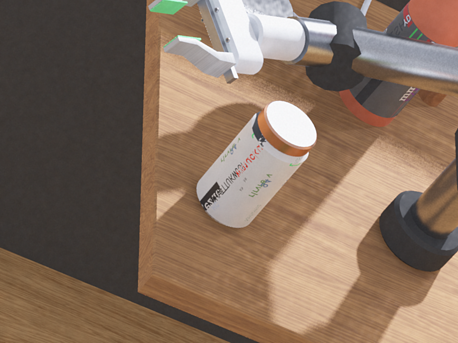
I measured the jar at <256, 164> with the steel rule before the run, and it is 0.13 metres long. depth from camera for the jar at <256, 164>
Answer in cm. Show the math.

Real size = 13.0 cm (as stated)
Endpoints: (211, 217), (302, 111)
Size in the image = √((302 − 211)² + (217 − 111)²) = 140 px
Focal length ≈ 2510 px
Depth = focal length × real size / size in the image = 2510 × 13.0 / 140 = 233.1 cm
